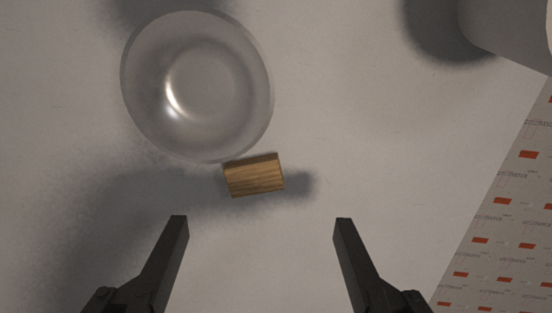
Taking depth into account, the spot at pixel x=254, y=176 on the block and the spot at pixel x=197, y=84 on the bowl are 0.073 metres apart.
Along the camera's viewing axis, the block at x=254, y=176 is 0.198 metres out.
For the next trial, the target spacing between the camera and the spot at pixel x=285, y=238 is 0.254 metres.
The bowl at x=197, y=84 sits 0.185 metres from the camera.
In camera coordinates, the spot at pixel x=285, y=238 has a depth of 0.24 metres.
